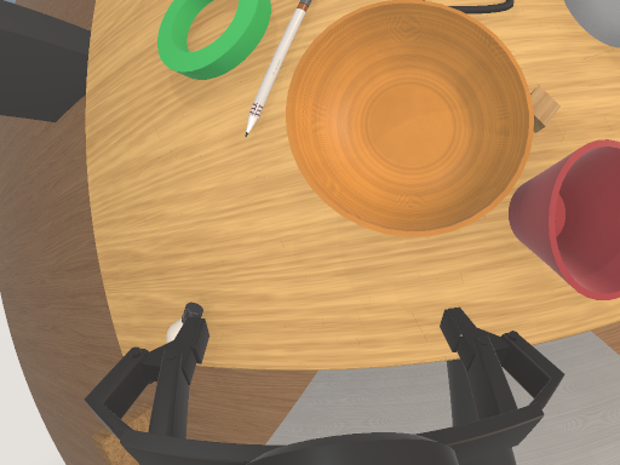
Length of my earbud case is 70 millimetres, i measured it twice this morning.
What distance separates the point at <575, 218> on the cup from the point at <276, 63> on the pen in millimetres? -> 244 millimetres.
